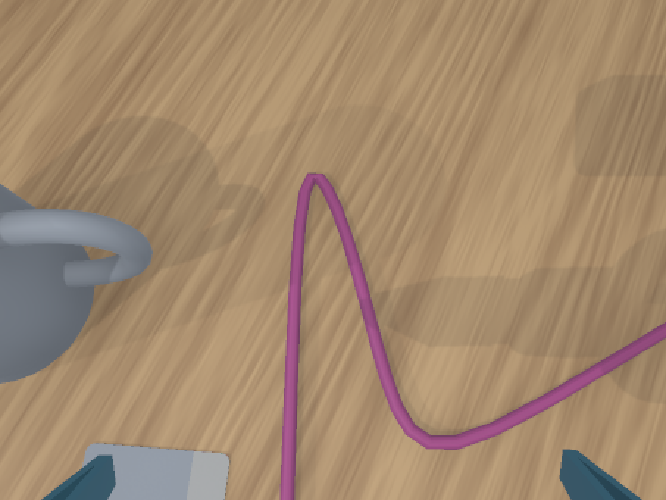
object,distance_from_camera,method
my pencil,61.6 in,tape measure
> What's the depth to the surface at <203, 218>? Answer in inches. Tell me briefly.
Seen from the camera, the surface at <203, 218> lies at a depth of 8.7 in.
